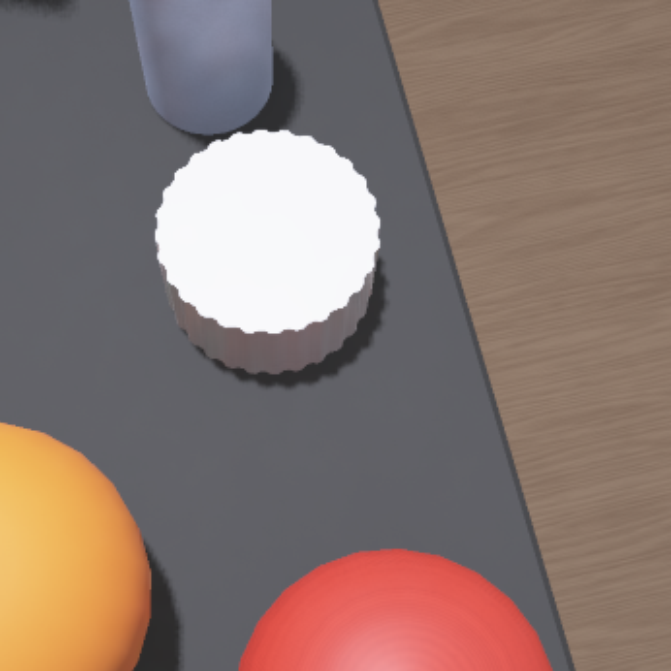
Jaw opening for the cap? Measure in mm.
About 51 millimetres
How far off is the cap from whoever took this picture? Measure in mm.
About 264 millimetres
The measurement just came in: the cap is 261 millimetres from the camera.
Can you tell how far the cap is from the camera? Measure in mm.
261 millimetres
